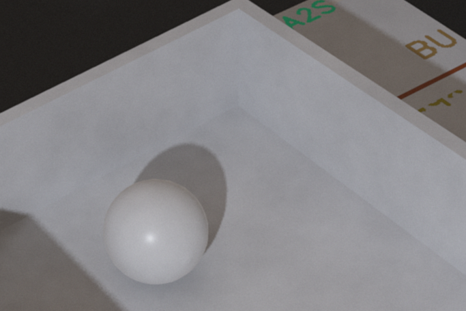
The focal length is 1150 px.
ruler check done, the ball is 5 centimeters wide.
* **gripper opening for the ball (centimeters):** 5
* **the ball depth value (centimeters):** 54
